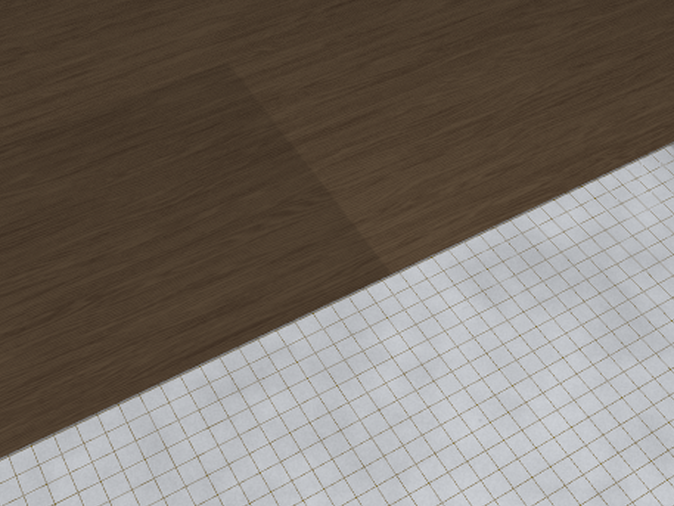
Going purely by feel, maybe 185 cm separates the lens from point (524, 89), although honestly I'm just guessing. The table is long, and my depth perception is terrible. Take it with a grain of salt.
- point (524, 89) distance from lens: 166 cm
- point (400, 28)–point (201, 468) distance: 157 cm
